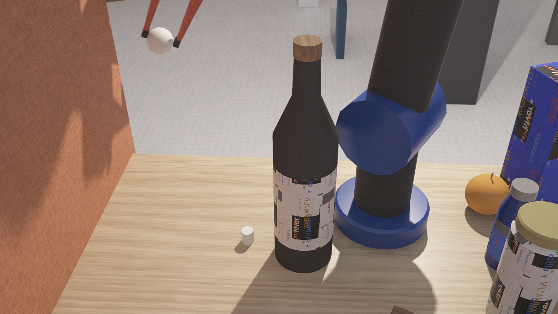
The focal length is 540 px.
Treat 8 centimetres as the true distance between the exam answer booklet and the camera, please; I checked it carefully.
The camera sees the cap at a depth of 73 centimetres.
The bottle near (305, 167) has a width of 7 centimetres.
